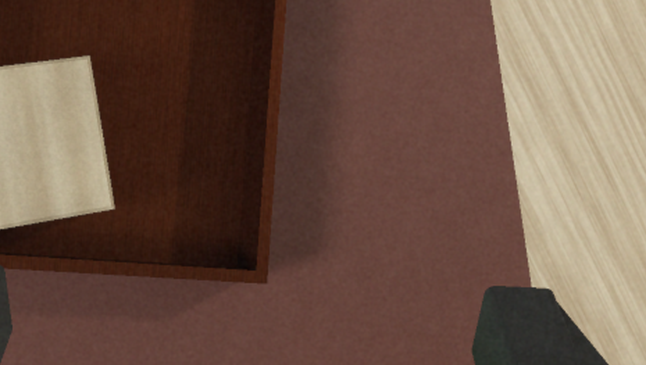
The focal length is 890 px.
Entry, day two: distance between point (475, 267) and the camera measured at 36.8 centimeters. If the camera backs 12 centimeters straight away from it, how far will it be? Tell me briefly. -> That comes to 48.8 centimeters.
